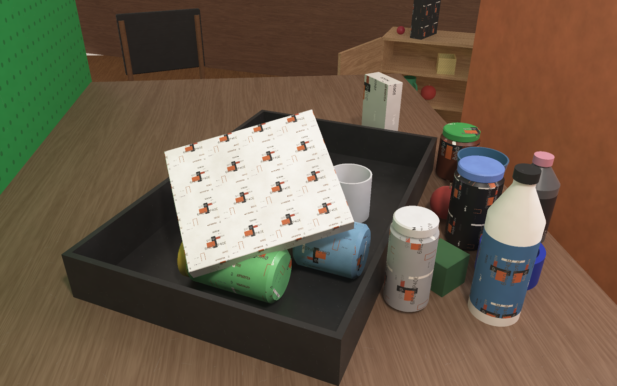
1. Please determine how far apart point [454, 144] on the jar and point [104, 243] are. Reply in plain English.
They're about 652 millimetres apart.
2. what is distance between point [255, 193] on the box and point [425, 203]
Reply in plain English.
Close to 388 millimetres.
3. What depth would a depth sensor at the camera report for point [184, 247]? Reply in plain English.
That's 680 millimetres.
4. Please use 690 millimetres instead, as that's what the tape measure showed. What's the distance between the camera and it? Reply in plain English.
The camera is 690 millimetres from point [184, 247].
